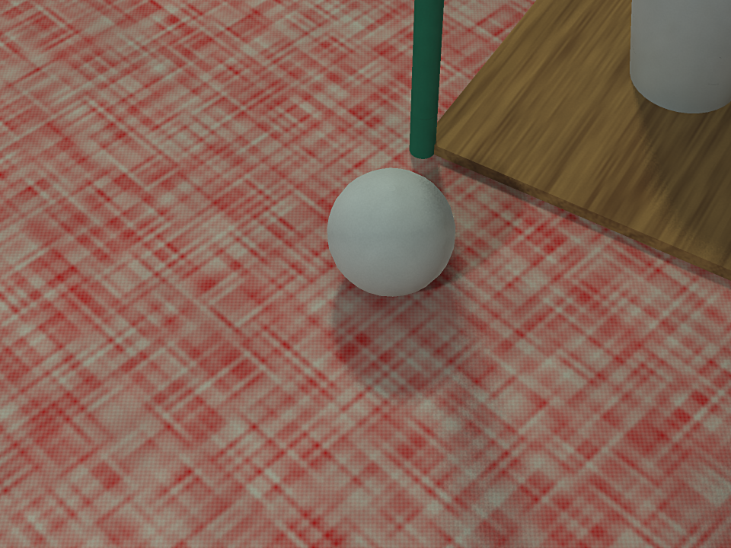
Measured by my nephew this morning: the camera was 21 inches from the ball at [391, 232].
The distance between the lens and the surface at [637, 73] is 25 inches.
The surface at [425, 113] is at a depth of 24 inches.
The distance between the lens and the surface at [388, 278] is 21 inches.
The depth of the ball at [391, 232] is 21 inches.
